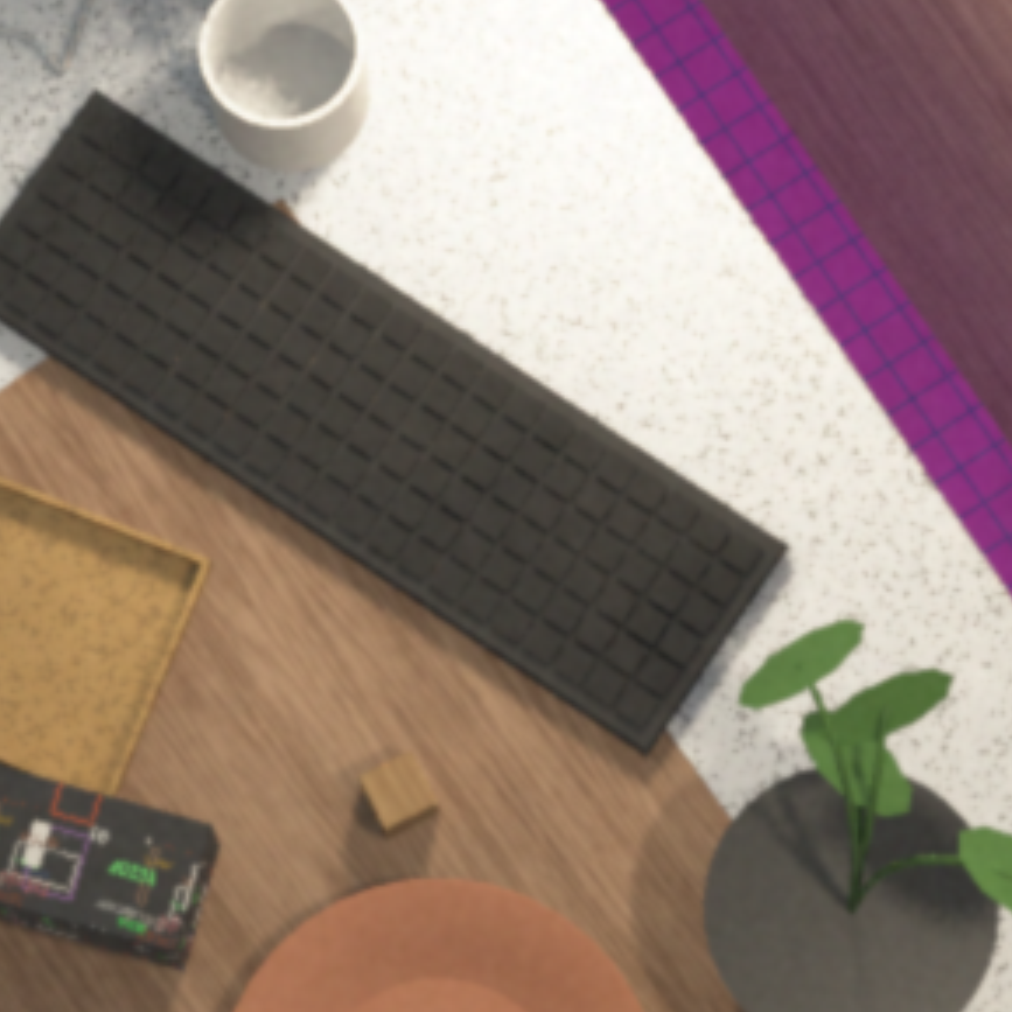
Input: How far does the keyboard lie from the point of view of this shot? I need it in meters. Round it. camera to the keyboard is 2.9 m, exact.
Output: 2.9
